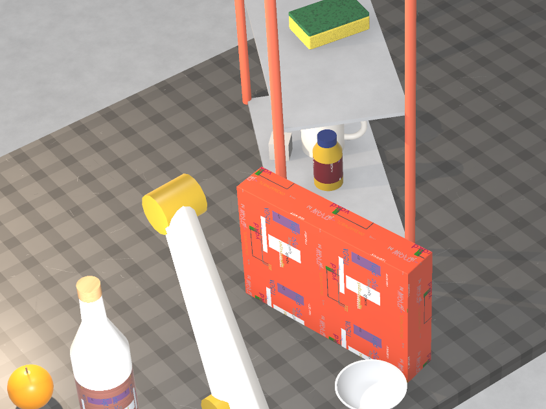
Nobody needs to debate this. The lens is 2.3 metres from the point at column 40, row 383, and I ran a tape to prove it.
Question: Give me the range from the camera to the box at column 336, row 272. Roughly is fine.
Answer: 2.3 metres

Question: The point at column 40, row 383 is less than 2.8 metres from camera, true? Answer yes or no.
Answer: yes

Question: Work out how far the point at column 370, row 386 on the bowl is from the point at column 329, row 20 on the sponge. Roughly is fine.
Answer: 0.5 metres

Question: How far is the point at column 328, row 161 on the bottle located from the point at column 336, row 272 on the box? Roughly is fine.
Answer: 0.3 metres

